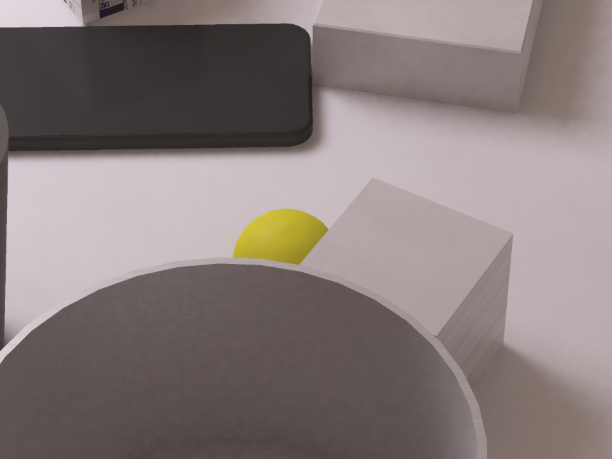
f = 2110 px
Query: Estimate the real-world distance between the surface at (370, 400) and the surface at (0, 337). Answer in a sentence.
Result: A string stretched from the surface at (370, 400) to the surface at (0, 337) would measure 15.4 centimetres.
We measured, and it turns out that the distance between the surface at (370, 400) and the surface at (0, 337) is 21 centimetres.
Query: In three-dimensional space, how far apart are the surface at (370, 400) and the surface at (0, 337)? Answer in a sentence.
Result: Going straight from the surface at (370, 400) to the surface at (0, 337) covers 21 centimetres.
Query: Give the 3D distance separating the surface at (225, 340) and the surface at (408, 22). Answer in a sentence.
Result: A straight line from the surface at (225, 340) to the surface at (408, 22) would be 30.1 centimetres long.
